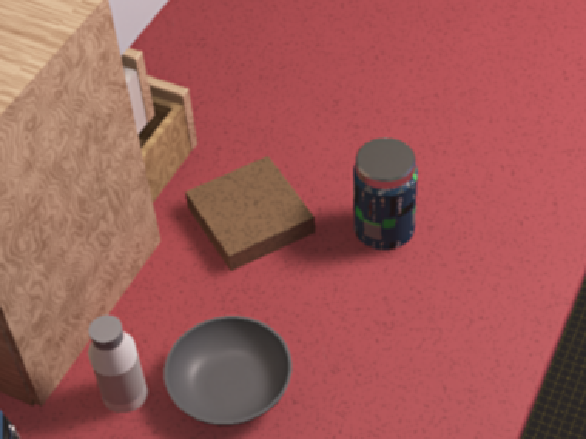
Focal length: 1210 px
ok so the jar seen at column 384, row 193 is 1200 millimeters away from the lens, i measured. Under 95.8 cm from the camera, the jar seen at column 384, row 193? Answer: No.
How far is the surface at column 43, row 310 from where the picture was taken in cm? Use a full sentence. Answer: The surface at column 43, row 310 has a depth from the camera of 111.5 cm.
